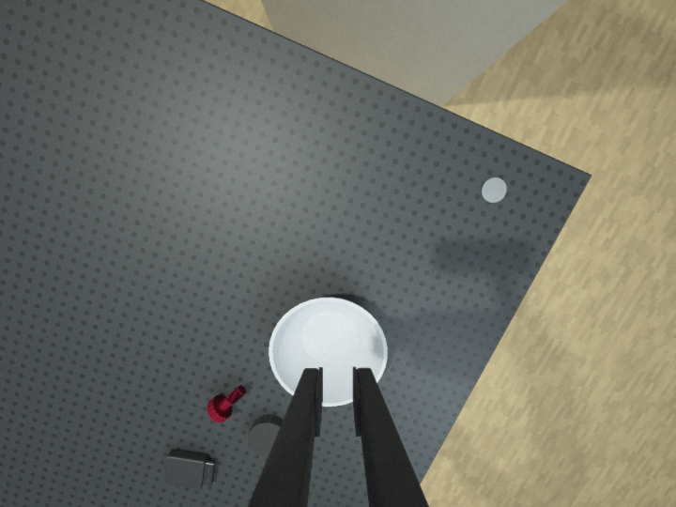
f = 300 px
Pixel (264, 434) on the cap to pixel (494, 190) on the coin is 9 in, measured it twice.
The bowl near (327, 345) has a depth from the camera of 8 in.
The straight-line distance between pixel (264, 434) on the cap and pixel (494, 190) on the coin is 9 in.
